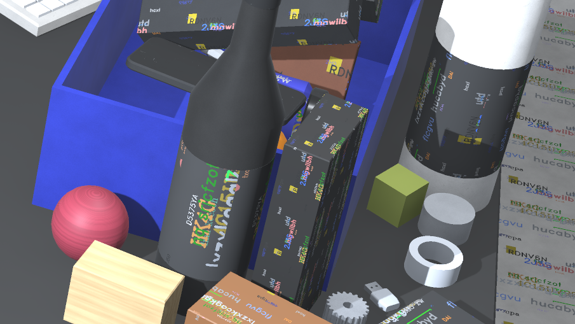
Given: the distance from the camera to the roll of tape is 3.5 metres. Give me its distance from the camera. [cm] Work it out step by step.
Depth ~ 350.0 cm, as given
No estimate is needed, so the answer is 350.0 cm.
